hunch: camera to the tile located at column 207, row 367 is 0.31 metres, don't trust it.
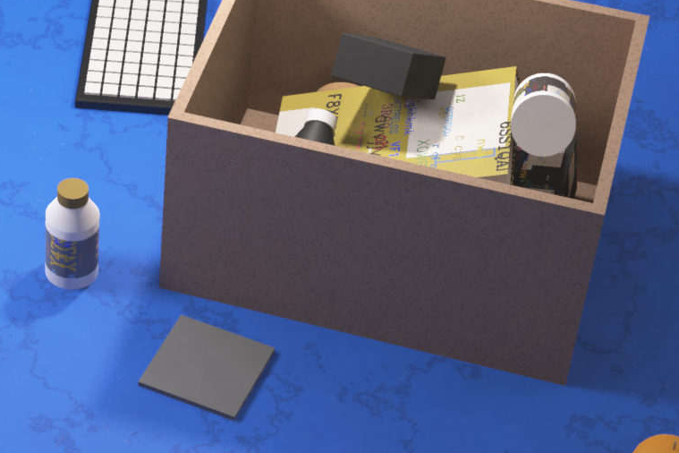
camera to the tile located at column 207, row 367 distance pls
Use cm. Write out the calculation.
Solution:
True size ≈ 9.9 cm
Opposite edges: (158, 349), (255, 384)
Size in pixels = √((255 - 158)² + (384 - 349)²) = 103 px
Focal length ≈ 2240 px
Distance = focal length · true size / size in pixels = 2240 · 9.9 / 103 = 215.3 cm
